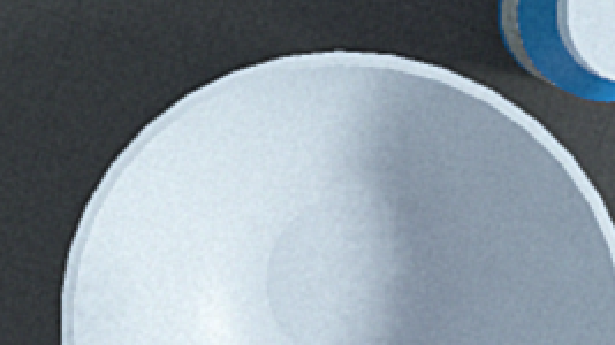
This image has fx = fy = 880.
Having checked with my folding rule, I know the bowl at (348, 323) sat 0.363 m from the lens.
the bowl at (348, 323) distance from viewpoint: 0.363 m.
